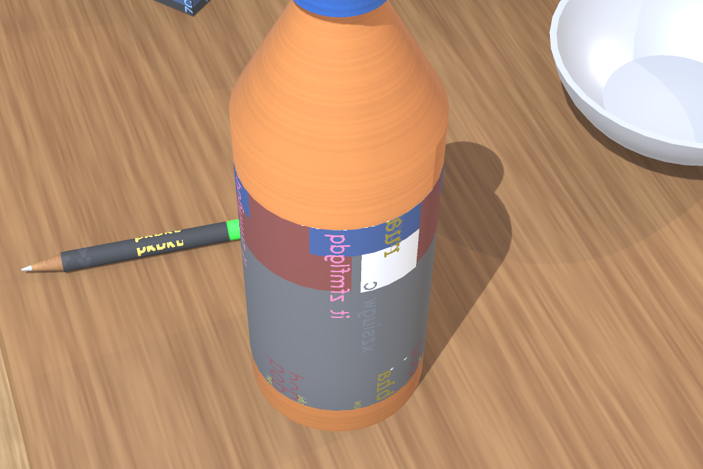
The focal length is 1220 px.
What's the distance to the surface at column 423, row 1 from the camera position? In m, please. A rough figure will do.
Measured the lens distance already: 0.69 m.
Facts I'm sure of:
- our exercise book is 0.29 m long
0.69 m.
